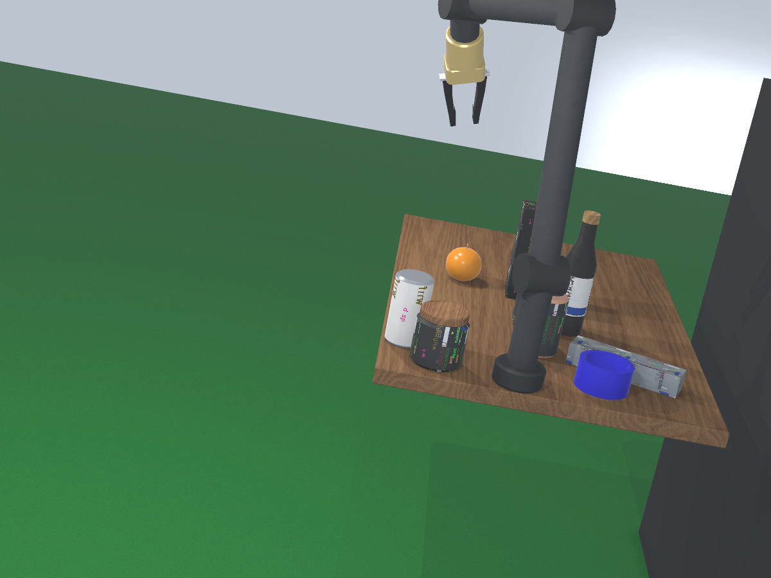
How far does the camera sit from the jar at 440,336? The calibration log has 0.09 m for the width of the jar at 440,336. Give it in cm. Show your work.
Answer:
Physical span = 9.0 cm (from the question)
Edge pixels: (413, 331), (466, 341)
Apparent span = √((466 − 413)² + (341 − 331)²) = 54 px
Focal length ≈ 1260 px
Distance from the camera = focal length × physical span / apparent span = 1260 × 9.0 / 54 = 210.0 cm
